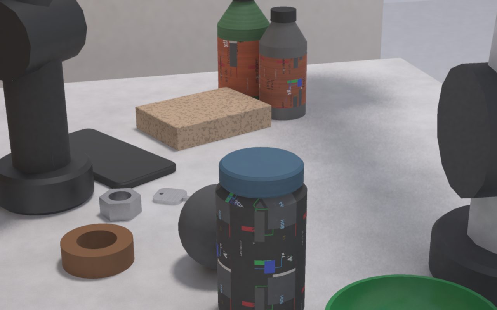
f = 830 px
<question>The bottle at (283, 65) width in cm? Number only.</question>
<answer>5.5</answer>
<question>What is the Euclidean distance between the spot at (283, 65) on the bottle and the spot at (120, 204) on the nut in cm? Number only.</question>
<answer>30.7</answer>
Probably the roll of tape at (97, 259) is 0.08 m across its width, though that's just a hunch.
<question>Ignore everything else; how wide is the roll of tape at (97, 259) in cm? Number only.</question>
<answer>5.6</answer>
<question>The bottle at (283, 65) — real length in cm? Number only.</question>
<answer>13.1</answer>
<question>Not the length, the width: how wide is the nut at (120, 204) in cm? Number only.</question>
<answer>3.6</answer>
